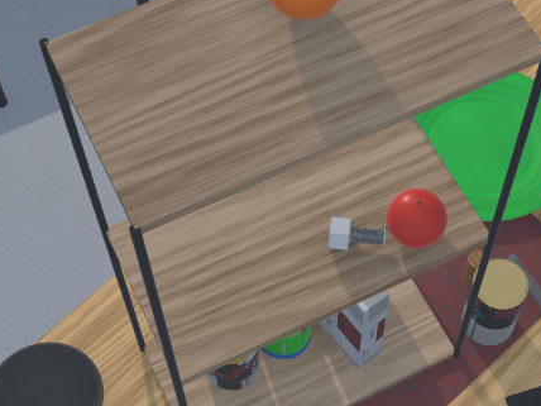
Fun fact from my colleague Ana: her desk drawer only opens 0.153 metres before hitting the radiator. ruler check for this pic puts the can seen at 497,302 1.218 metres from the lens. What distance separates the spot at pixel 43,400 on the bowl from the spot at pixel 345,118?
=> 0.649 metres
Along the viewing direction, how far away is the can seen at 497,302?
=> 1.218 metres
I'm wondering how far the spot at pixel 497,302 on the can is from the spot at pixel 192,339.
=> 0.367 metres
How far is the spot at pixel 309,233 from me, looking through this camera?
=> 1.058 metres
